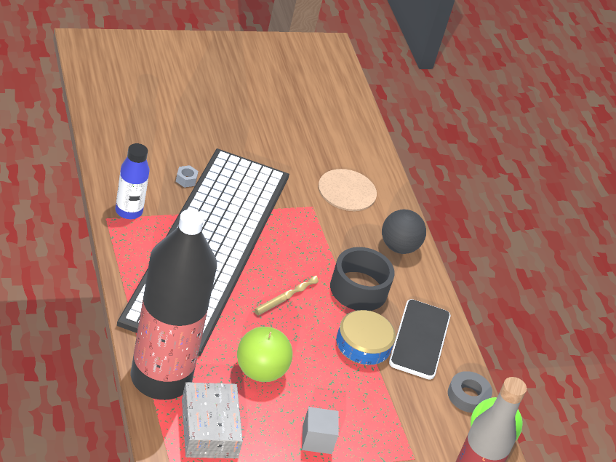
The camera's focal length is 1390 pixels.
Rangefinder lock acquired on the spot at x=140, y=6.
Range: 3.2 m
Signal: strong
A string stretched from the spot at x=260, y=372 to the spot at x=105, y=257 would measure 0.3 m.
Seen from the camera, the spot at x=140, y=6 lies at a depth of 3.2 m.
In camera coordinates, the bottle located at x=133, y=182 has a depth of 1.7 m.
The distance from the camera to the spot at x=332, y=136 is 2 m.
